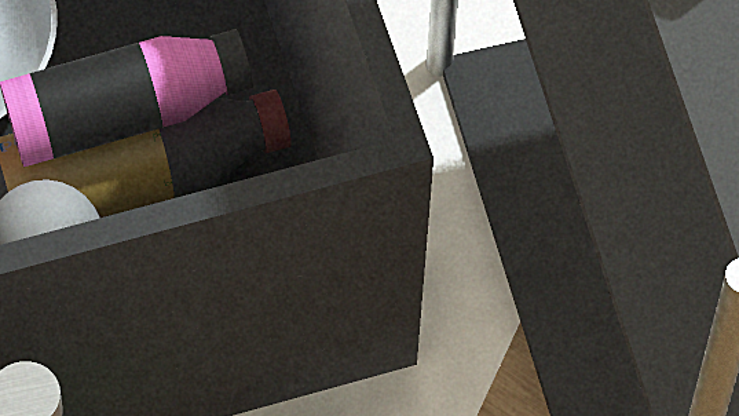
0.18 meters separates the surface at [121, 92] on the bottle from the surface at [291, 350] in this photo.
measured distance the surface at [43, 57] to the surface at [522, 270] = 0.32 meters.
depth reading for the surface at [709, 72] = 1.54 meters.
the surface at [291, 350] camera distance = 1.99 meters.
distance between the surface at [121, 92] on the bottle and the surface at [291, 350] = 0.18 meters.
